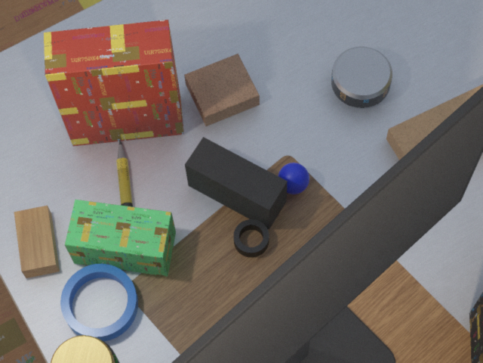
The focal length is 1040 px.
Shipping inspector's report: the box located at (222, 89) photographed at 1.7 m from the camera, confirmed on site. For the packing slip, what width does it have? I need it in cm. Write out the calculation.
Depth = 170.0 cm (given)
Endpoints: (193, 101), (250, 78)
Size in pixels = √((250 − 193)² + (101 − 78)²) = 61 px
True size = depth × size in pixels / focal length = 170.0 × 61 / 1040 = 10.0 cm
